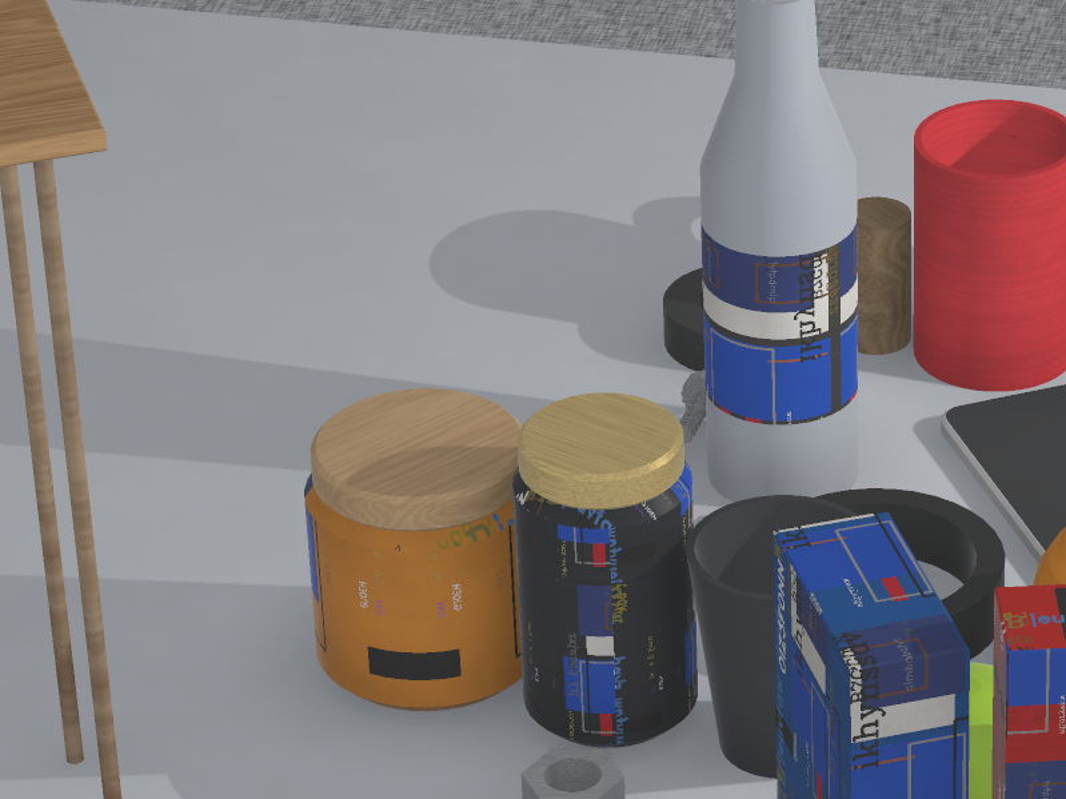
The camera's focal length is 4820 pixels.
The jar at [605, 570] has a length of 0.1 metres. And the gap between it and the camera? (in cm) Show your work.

Physical span = 10.0 cm (your figure)
Endpoints: (599, 392), (611, 747)
Apparent span = √((611 - 599)² + (747 - 392)²) = 355 px
Distance = focal length · physical span / apparent span = 4820 · 10.0 / 355 = 135.8 cm
